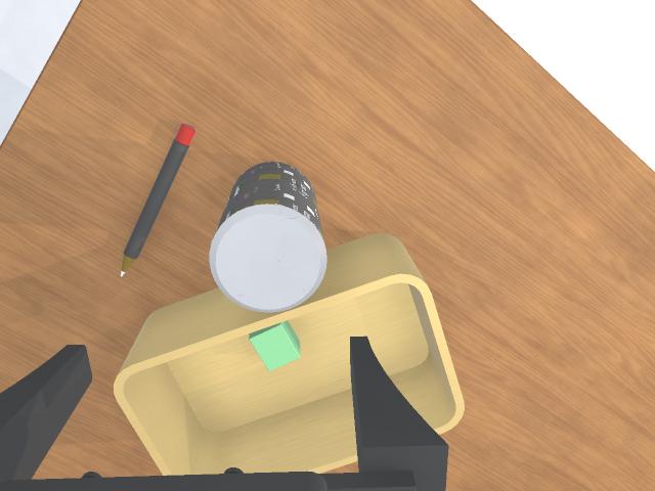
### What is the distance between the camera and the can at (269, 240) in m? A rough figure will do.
0.28 m

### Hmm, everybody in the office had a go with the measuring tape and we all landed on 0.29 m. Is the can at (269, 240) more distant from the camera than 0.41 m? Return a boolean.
False

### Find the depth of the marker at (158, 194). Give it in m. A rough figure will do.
0.39 m

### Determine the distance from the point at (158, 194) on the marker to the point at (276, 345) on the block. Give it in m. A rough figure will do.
0.15 m

